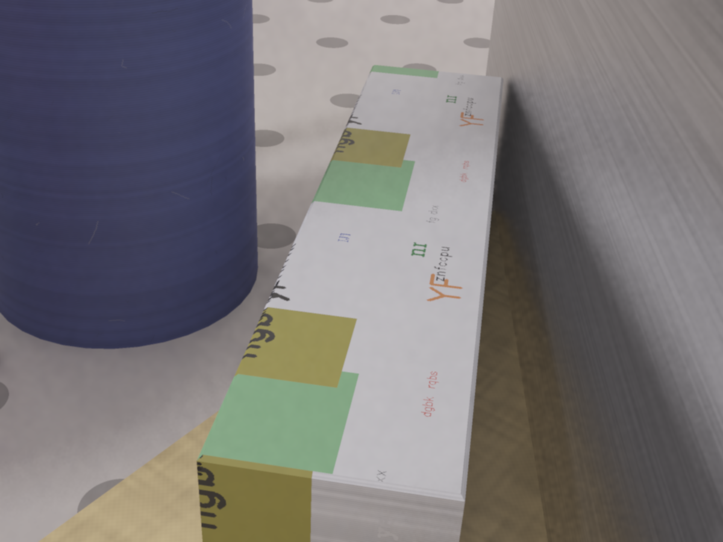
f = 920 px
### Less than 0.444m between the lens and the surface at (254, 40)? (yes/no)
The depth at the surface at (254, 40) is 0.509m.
No.

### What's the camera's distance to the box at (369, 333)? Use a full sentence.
The camera depth at the box at (369, 333) is 0.205m.

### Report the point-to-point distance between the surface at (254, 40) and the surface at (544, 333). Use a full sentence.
The Euclidean distance from the surface at (254, 40) to the surface at (544, 333) measures 0.326m.

